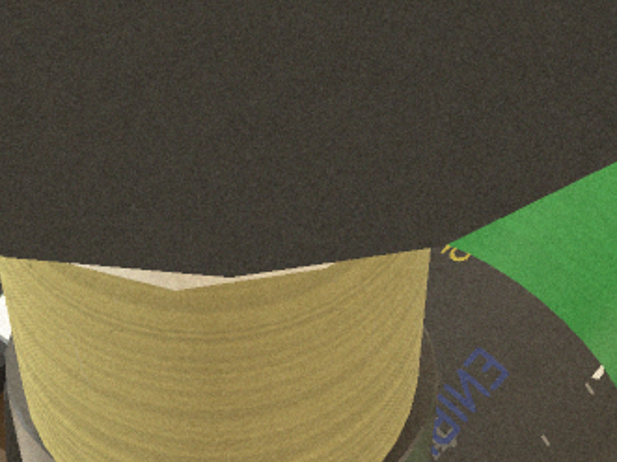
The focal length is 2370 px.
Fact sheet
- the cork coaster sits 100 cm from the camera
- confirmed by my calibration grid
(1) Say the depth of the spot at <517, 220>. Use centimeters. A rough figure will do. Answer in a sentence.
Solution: The depth is 42 cm.
